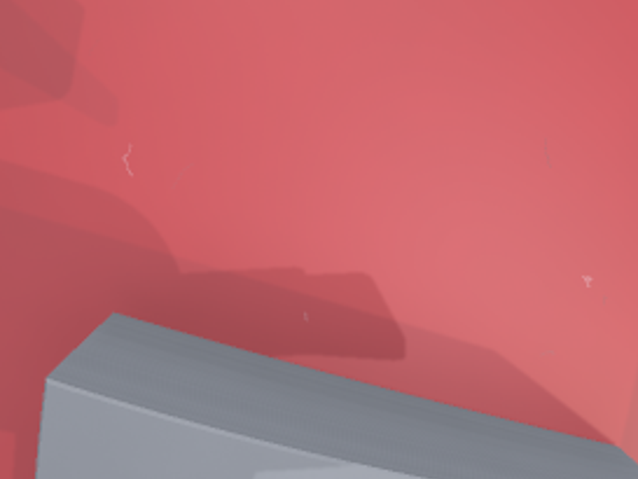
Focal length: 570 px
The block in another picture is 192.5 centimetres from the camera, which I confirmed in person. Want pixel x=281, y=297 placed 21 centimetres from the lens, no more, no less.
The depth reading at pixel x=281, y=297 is 17.5 centimetres.
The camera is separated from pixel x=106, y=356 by 13.7 centimetres.
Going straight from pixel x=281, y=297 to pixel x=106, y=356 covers 5.9 centimetres.
